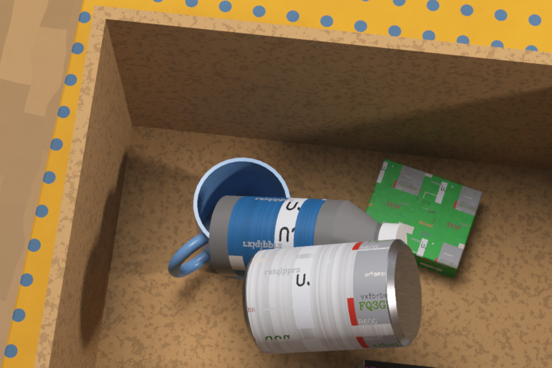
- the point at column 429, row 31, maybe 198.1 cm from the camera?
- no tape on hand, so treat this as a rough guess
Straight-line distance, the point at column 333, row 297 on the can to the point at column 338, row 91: 22 cm.
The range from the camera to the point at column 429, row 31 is 126.9 cm.
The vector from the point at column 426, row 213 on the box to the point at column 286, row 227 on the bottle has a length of 19.2 cm.
